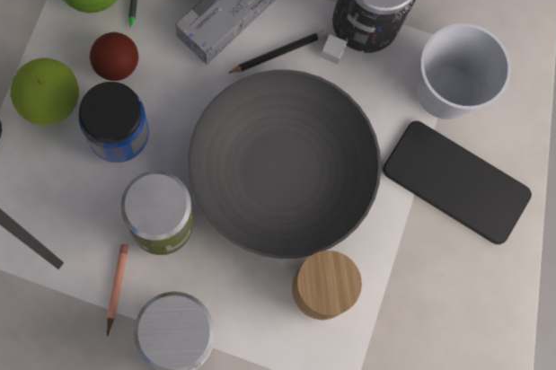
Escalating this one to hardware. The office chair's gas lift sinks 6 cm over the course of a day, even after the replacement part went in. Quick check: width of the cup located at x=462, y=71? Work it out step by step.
Distance from the camera ≈ 103.9 cm
Opposite edges: (416, 86), (505, 50)
Size in the image = √((505 − 416)² + (86 − 50)²) = 96 px
Focal length ≈ 1020 px
Physical size = distance from the camera × size in the image ÷ focal length = 103.9 × 96 ÷ 1020 = 9.8 cm
